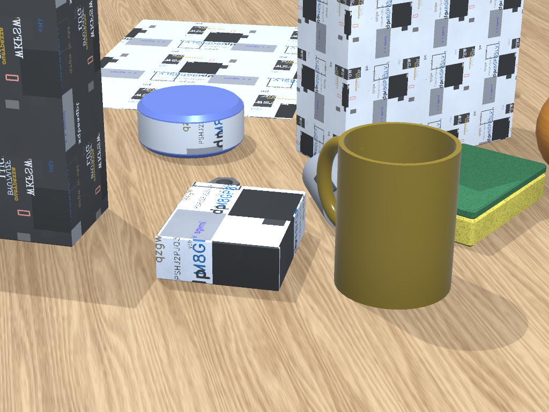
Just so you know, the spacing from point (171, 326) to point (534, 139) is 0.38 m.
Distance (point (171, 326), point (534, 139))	0.38 m
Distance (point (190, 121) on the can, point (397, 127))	0.21 m
